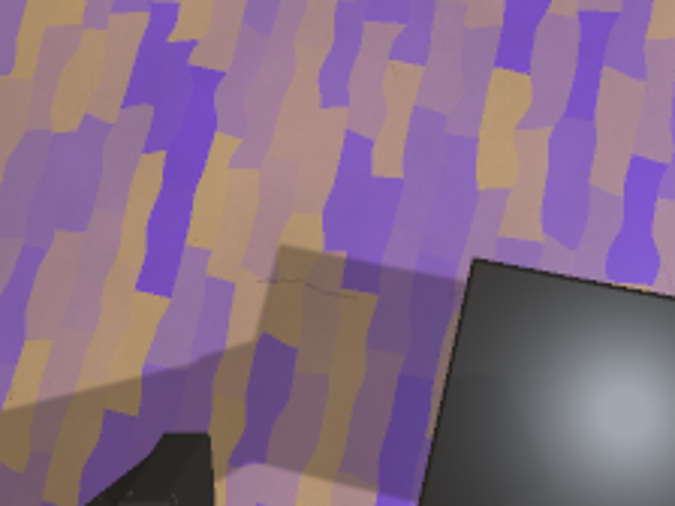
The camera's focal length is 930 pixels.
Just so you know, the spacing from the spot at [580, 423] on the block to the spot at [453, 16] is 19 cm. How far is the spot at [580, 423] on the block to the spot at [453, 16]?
19 cm
